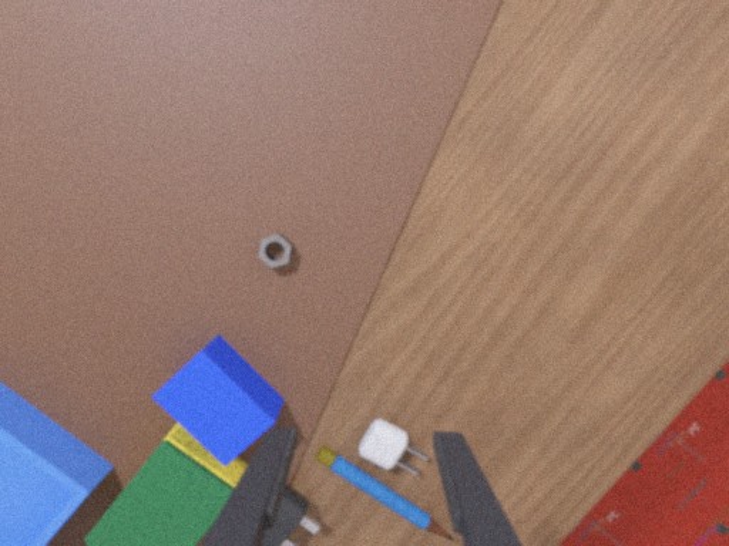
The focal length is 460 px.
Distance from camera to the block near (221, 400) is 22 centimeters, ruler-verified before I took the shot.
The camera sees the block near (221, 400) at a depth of 22 centimeters.
